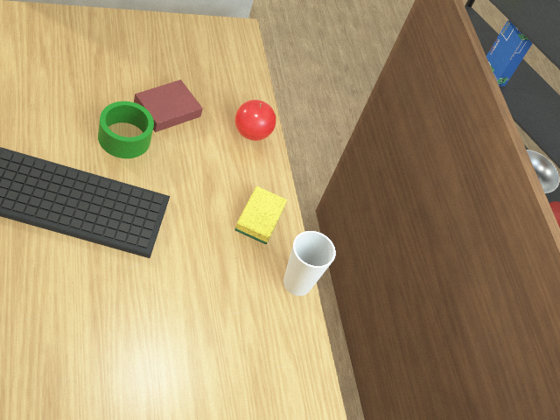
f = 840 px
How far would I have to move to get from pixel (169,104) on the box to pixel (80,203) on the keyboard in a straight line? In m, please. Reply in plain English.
The direct distance between pixel (169,104) on the box and pixel (80,203) on the keyboard works out to 0.28 m.
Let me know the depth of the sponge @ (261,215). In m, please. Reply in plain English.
The camera sees the sponge @ (261,215) at a depth of 1.47 m.
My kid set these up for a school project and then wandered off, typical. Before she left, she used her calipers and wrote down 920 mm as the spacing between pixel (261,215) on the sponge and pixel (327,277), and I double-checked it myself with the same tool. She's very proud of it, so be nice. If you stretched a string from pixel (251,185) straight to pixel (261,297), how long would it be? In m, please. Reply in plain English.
Between pixel (251,185) and pixel (261,297), the distance is 0.24 m.
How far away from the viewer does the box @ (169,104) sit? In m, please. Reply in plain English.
The distance from the camera to the box @ (169,104) is 1.57 m.
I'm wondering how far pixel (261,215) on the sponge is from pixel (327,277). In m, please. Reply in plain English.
Between pixel (261,215) on the sponge and pixel (327,277), the distance is 0.92 m.
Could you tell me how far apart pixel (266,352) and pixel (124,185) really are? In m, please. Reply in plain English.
In the real scene, pixel (266,352) and pixel (124,185) are separated by 0.38 m, point to point.
